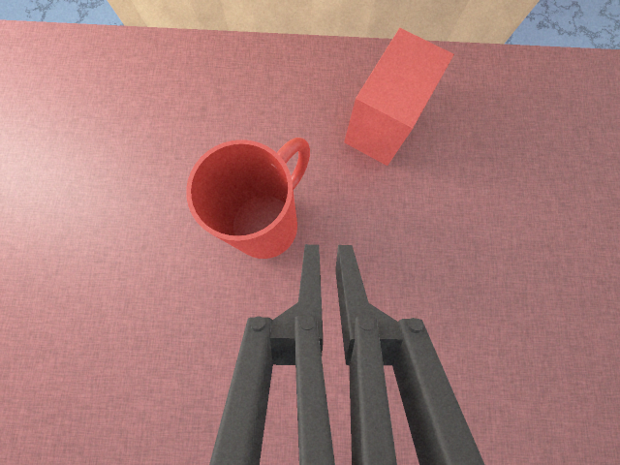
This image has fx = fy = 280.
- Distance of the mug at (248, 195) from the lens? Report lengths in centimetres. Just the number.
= 28.4
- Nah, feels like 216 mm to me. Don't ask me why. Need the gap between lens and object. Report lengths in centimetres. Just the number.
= 28.4
